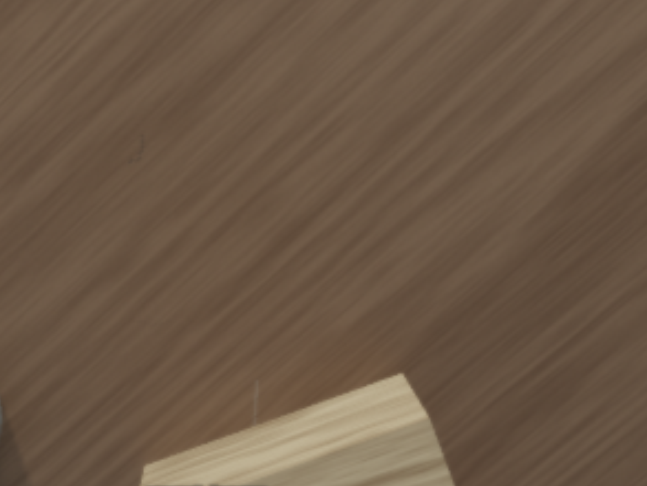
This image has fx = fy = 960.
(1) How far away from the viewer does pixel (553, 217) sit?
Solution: 22.8cm.
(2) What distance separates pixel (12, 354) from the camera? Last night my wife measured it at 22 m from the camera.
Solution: It looks closer to 22.1cm, so I'd double-check that 22 m.
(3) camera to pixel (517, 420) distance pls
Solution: It's roughly 23.5cm from the lens.
